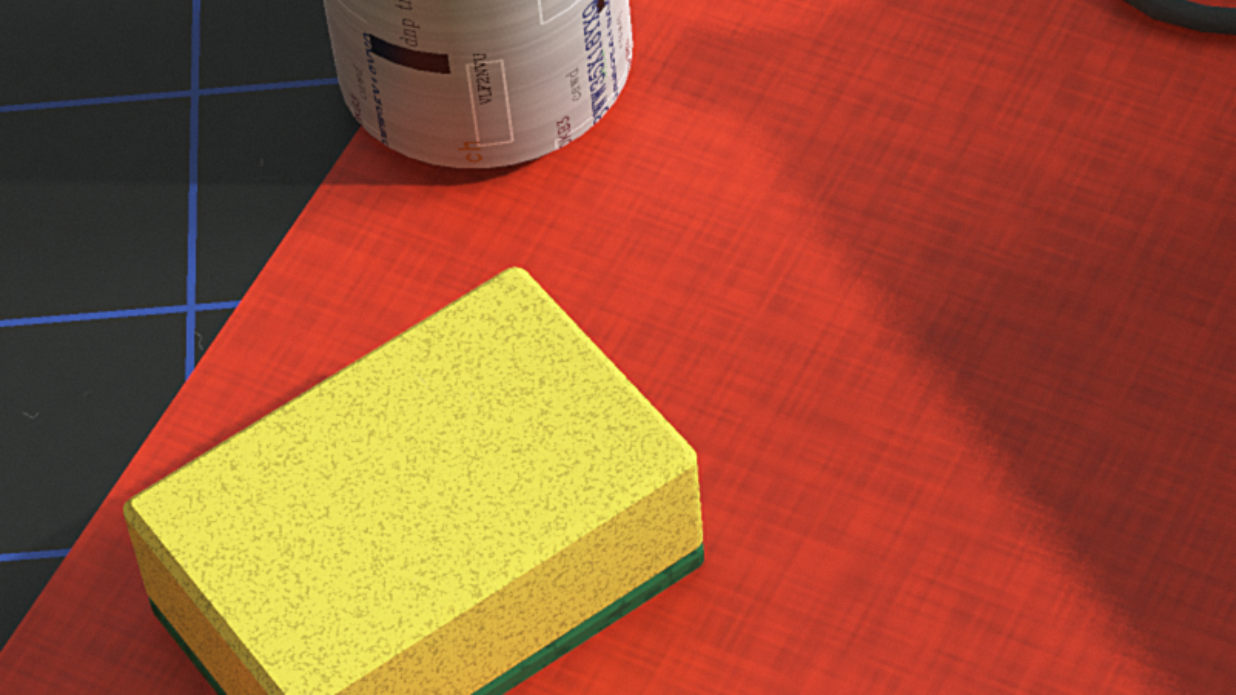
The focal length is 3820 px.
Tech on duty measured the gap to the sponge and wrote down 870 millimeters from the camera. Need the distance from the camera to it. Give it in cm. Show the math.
Distance from the camera ≈ 87.0 cm, as given
There's nothing to calculate: the depth is 87.0 cm.
